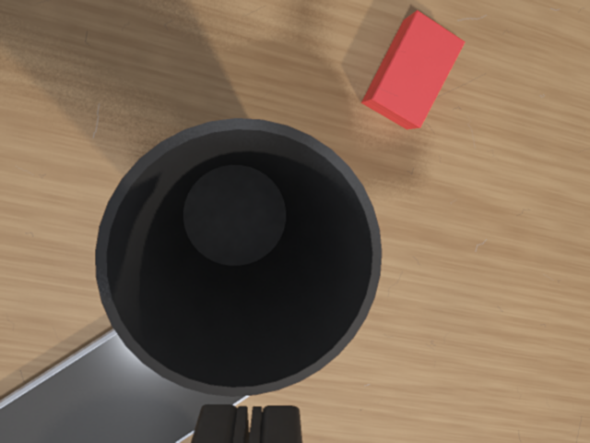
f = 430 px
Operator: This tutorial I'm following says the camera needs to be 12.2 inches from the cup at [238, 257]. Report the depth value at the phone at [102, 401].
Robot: Depth: 8.6 inches.
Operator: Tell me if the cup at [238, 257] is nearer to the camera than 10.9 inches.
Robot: yes
